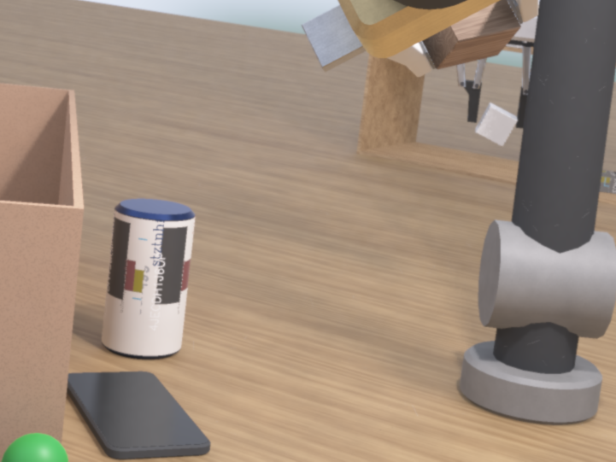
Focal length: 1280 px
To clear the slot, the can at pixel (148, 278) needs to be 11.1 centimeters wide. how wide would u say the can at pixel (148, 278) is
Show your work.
Depth ~ 104.6 cm
Endpoints: (108, 275), (187, 283)
Apparent span = sqrt((187 - 108)**2 + (283 - 275)**2) = 79 px
Real span = depth * apparent span / focal length = 104.6 * 79 / 1280 = 6.5 cm
